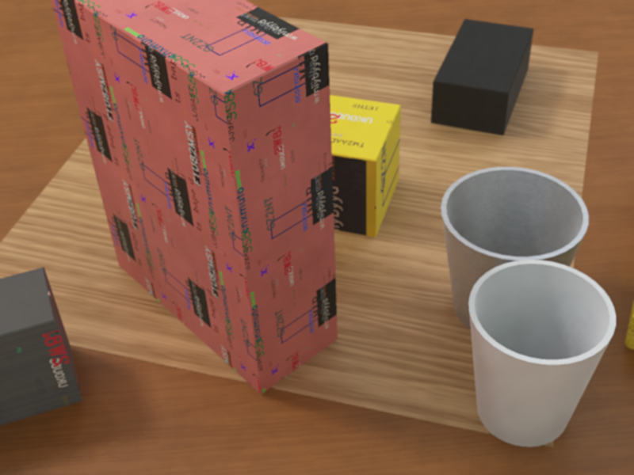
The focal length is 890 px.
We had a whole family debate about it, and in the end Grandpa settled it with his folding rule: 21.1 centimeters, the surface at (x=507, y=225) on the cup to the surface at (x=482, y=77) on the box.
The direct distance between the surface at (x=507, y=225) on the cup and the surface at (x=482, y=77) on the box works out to 21.1 centimeters.
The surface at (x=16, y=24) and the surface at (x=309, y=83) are 67.1 centimeters apart.
